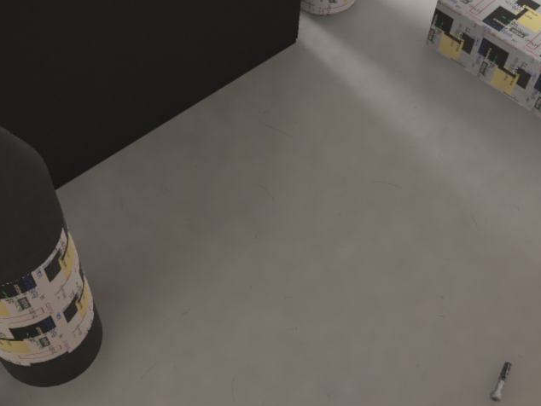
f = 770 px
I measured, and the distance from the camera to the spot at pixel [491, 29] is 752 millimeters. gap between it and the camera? 752 millimeters
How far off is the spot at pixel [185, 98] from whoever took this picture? around 750 millimeters
